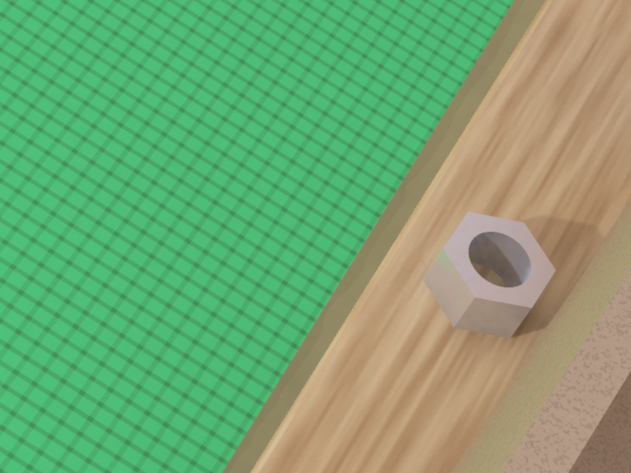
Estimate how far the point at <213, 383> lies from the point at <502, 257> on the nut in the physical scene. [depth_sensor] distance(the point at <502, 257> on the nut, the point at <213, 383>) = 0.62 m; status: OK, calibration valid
0.62 m
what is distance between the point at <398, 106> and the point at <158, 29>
0.14 m
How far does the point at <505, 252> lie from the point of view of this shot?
0.75 m
